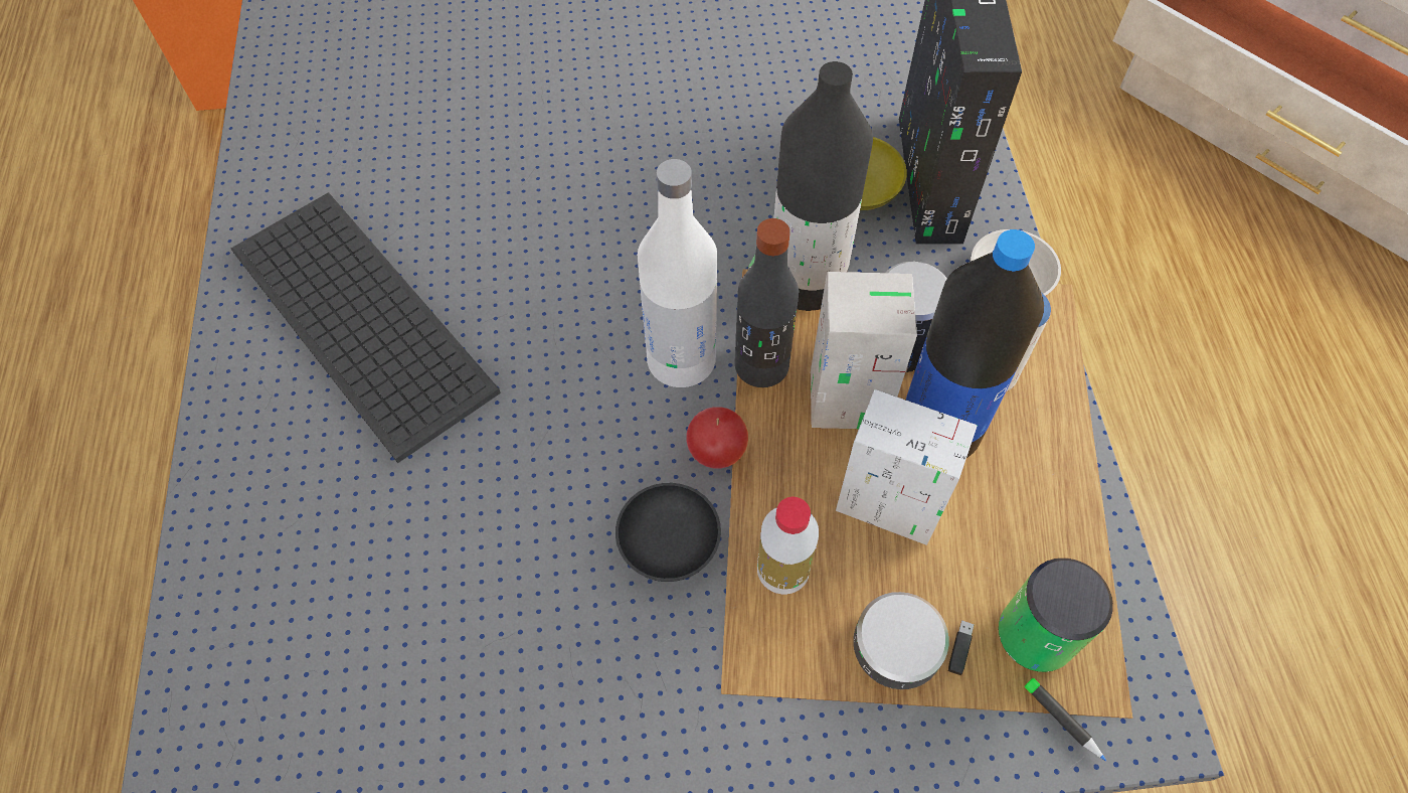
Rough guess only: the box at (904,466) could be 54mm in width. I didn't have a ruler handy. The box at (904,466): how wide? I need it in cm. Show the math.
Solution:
Distance ≈ 93.6 cm
Endpoints: (852, 449), (954, 486)
Apparent size = sqrt((954 - 852)^2 + (486 - 449)^2) = 109 px
Focal length ≈ 1050 px
Real size = distance * apparent size / focal length = 93.6 * 109 / 1050 = 9.7 cm
